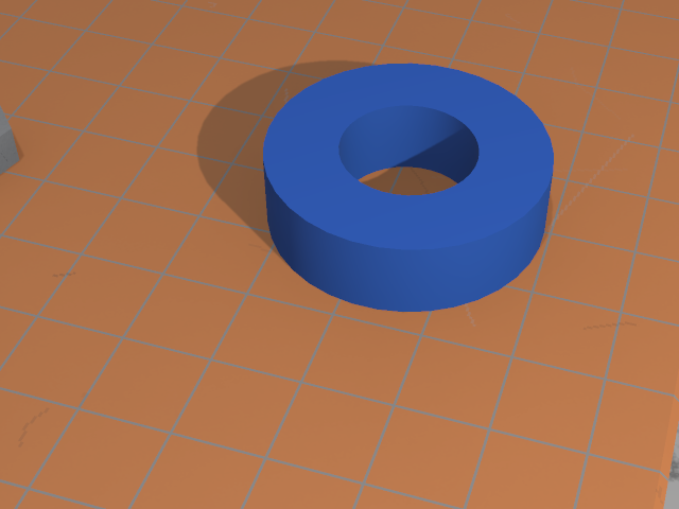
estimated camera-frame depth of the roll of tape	25.8 cm.
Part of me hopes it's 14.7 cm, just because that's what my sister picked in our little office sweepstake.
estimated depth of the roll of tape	25.8 cm.
